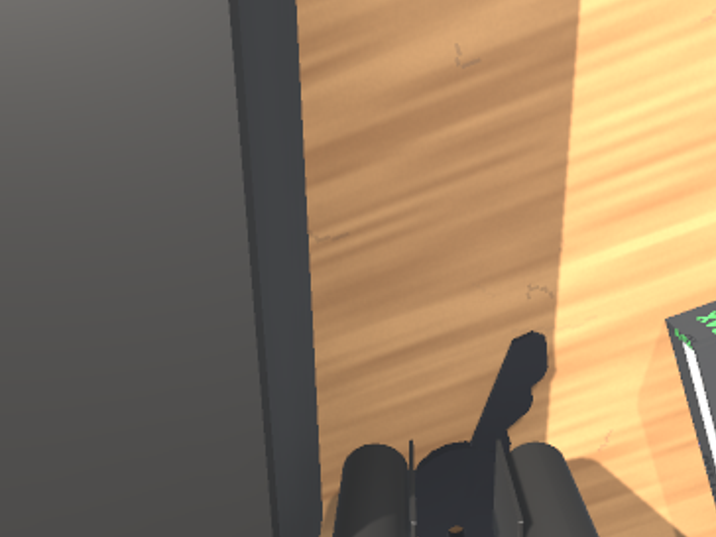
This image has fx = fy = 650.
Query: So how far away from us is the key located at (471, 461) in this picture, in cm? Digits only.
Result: 13.6
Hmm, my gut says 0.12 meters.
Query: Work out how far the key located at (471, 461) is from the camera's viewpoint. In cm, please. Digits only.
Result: 13.6
